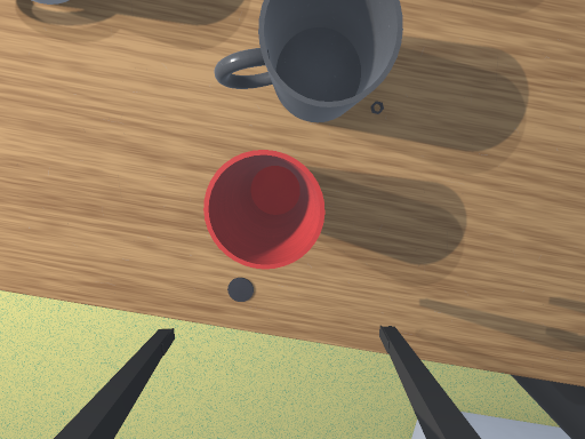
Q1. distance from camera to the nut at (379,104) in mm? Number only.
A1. 281

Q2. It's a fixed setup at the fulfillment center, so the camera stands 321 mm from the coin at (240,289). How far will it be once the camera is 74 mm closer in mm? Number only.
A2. 247

